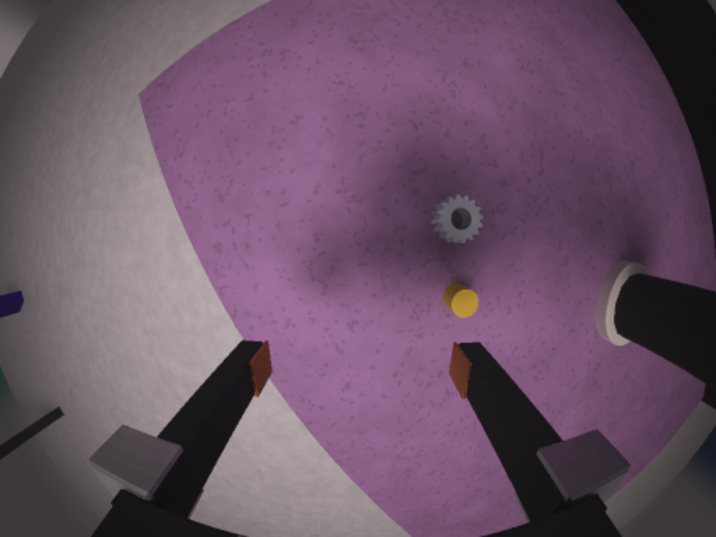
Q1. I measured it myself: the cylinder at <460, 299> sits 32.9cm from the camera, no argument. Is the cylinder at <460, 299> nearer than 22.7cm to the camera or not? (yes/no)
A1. no

